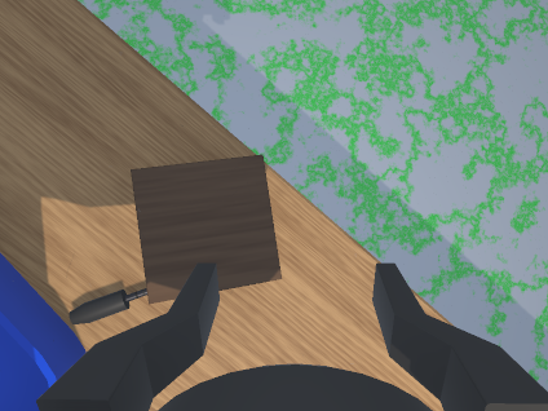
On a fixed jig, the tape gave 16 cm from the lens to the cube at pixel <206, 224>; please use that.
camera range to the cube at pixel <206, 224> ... 16 cm
